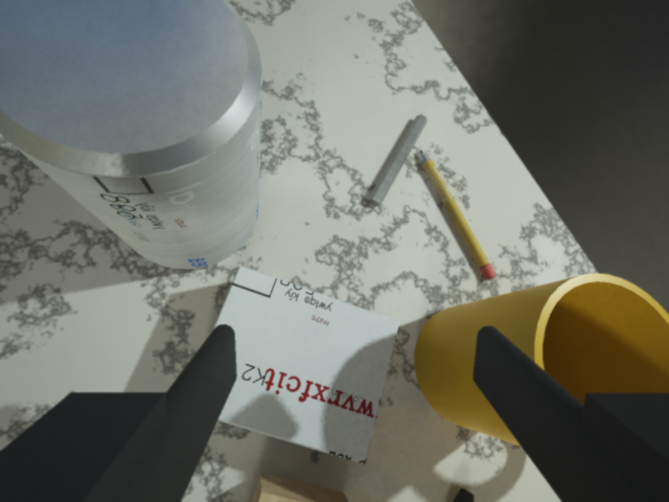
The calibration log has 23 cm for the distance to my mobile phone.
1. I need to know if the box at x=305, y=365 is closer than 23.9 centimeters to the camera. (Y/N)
Y
